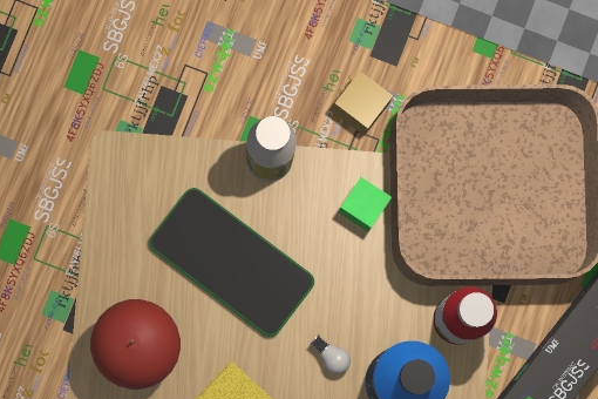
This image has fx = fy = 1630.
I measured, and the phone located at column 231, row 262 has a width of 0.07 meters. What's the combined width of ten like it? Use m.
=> 0.7
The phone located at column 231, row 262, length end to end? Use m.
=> 0.15
